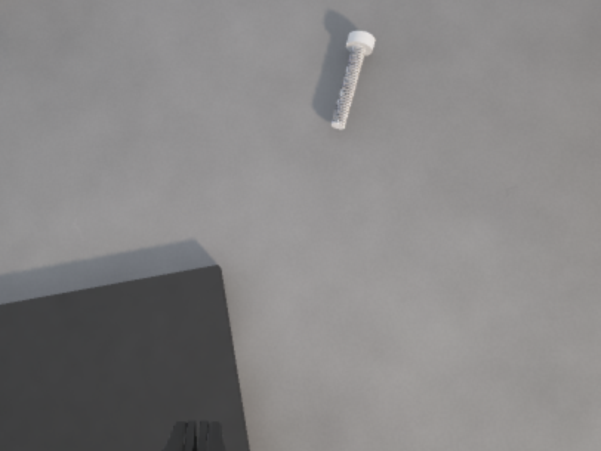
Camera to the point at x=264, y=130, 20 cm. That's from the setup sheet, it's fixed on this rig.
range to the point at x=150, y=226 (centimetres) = 19.4
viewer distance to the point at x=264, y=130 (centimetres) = 20
